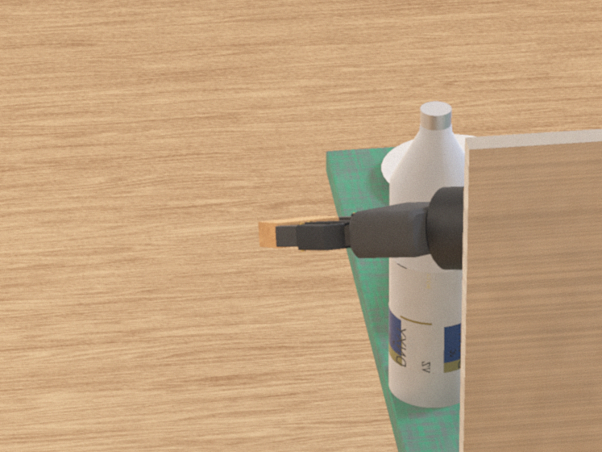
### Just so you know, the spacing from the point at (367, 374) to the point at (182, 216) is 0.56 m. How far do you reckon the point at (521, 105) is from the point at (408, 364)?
~2.1 m

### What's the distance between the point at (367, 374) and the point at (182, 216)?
0.56 m

